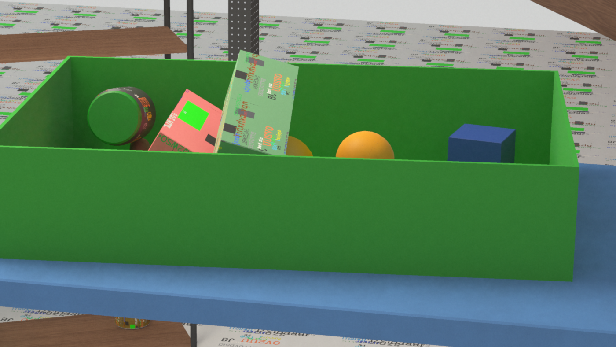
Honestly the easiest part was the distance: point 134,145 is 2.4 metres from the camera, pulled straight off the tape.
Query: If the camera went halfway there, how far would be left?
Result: 1.2 metres
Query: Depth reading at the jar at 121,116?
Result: approx. 2.3 metres
